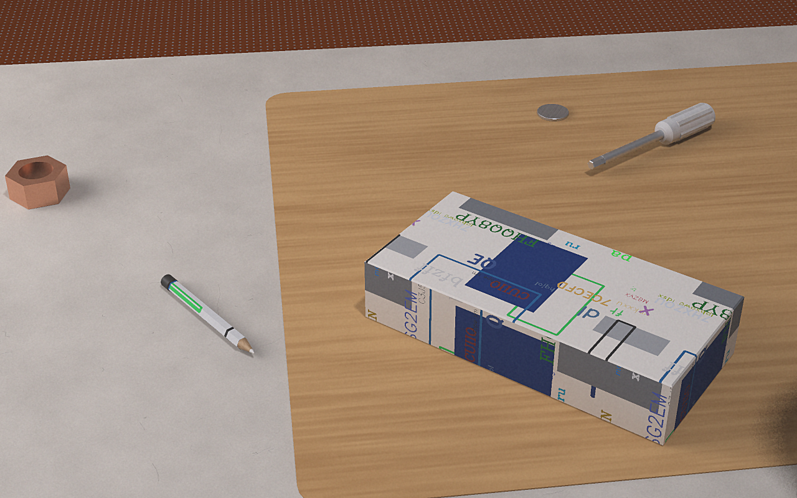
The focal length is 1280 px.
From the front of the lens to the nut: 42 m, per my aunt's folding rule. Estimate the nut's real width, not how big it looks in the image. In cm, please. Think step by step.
42 m can't be right, so I'll go by the picture.
Distance from the camera ~ 78.4 cm
Edges: (7, 187), (68, 176)
Apparent size = sqrt((68 - 7)**2 + (187 - 176)**2) = 62 px
Actual size = distance from the camera * apparent size / focal length = 78.4 * 62 / 1280 = 3.8 cm
